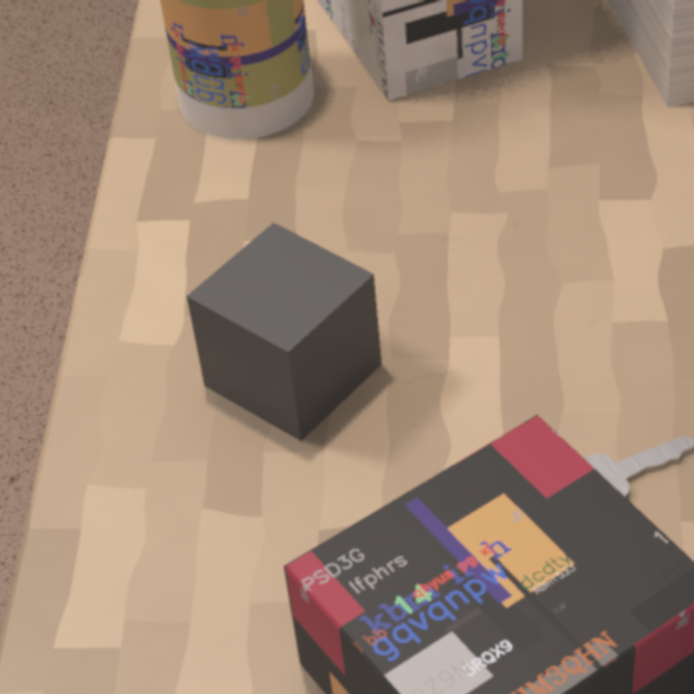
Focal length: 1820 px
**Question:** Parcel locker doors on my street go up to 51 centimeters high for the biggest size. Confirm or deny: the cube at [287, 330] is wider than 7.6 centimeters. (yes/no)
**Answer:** no

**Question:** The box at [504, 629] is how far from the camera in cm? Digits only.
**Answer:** 49

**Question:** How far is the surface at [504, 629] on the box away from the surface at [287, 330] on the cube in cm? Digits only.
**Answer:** 13.8

